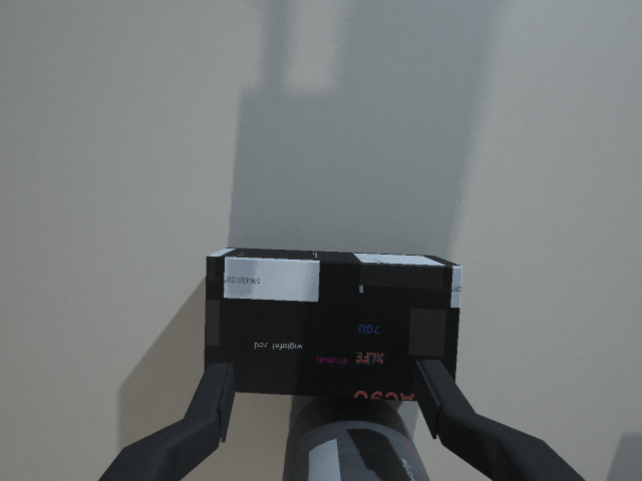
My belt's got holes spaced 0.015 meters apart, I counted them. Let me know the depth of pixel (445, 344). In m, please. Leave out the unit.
0.18

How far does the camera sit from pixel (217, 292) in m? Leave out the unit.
0.177

